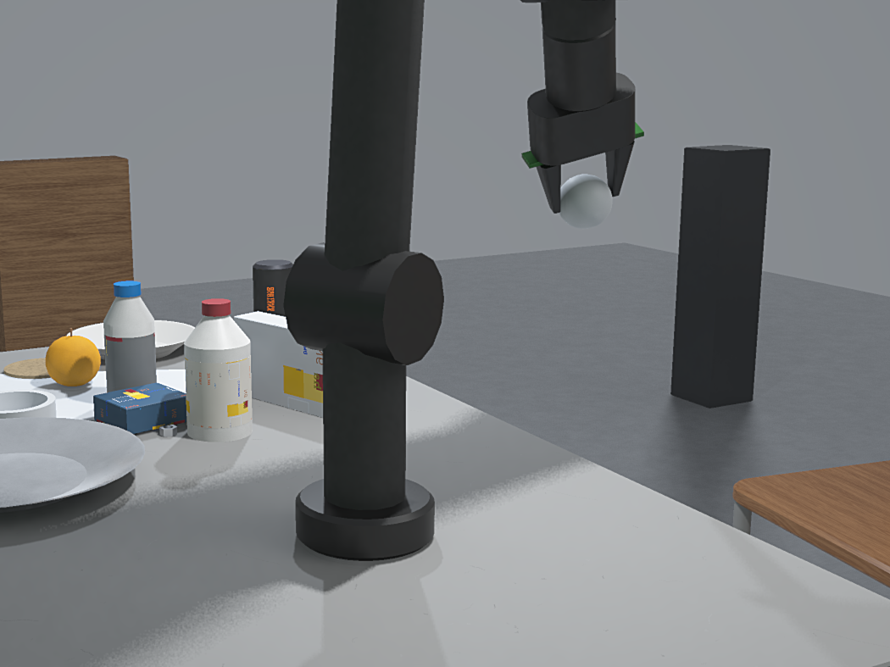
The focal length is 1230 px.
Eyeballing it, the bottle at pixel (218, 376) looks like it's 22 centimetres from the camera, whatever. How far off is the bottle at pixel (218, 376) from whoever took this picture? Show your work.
Actual span: about 14.8 cm
Endpoints: (215, 298), (220, 441)
Apparent span = sqrt((220 - 215)^2 + (441 - 298)^2) = 143 px
Depth = focal length * actual span / apparent span = 1230 * 14.8 / 143 = 127.3 cm
